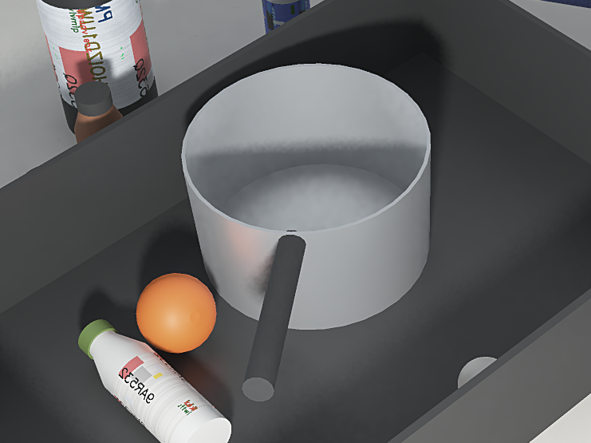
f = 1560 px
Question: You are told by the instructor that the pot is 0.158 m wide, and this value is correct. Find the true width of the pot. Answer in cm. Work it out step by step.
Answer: Real span = 15.8 cm (your figure)
So the width is 15.8 cm.
